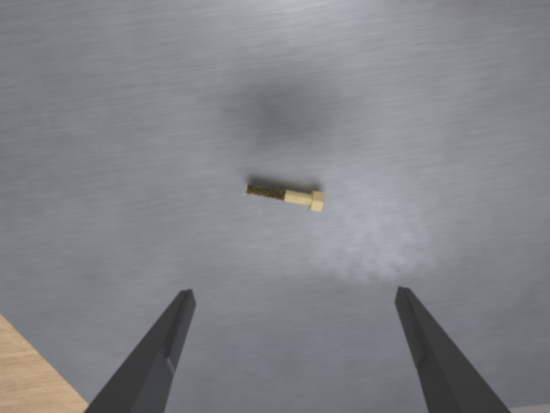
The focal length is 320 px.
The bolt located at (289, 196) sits 8.1 inches from the camera.
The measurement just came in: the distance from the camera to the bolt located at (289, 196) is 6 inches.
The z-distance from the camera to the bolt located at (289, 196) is 6 inches.
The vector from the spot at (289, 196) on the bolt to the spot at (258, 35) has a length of 2.6 inches.
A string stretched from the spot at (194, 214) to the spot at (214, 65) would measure 2.8 inches.
